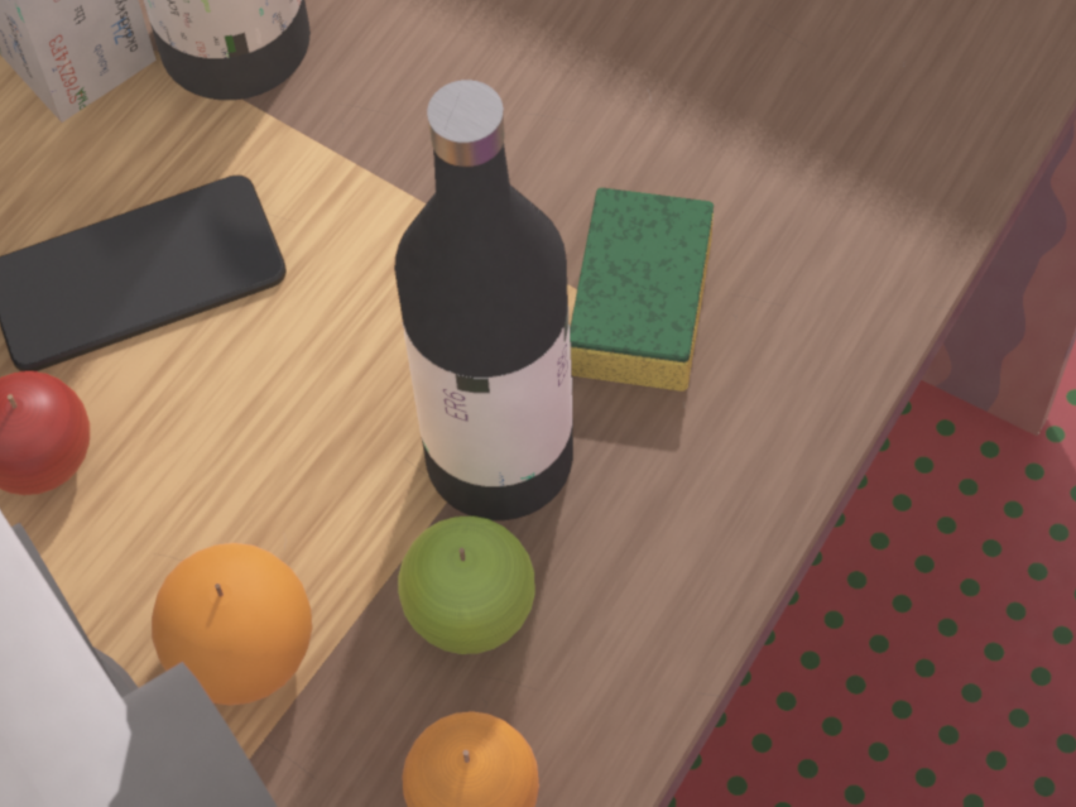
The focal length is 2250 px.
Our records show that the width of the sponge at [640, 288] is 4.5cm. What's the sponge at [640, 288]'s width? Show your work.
Actual size ~ 4.5 cm, as given
Answer: 4.5 cm
